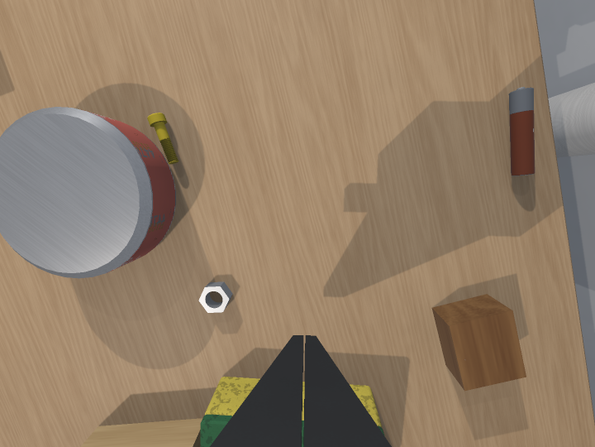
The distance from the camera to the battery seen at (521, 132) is 157 millimetres.
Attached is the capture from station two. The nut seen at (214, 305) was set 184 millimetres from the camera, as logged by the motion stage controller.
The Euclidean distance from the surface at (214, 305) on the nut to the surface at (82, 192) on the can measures 92 millimetres.
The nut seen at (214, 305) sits 184 millimetres from the camera.
